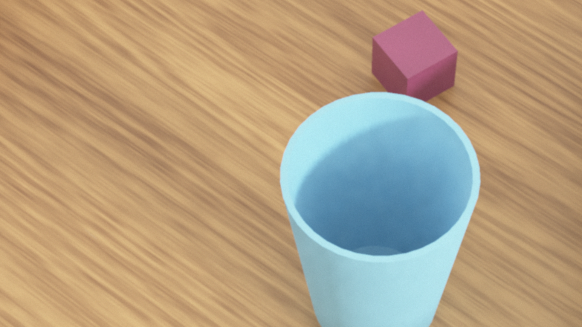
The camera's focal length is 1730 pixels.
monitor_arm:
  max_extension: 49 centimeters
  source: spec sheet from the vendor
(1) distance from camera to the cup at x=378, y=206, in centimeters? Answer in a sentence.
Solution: Seen from the camera, the cup at x=378, y=206 lies at a depth of 81.2 centimeters.
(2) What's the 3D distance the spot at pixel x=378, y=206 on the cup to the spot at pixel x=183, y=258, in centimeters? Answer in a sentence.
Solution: As the crow flies, the spot at pixel x=378, y=206 on the cup to the spot at pixel x=183, y=258 is 10.1 centimeters.
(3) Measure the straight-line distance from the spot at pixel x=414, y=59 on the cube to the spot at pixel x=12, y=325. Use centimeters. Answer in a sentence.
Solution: Measured point to point, the spot at pixel x=414, y=59 on the cube and the spot at pixel x=12, y=325 are 23.6 centimeters apart.
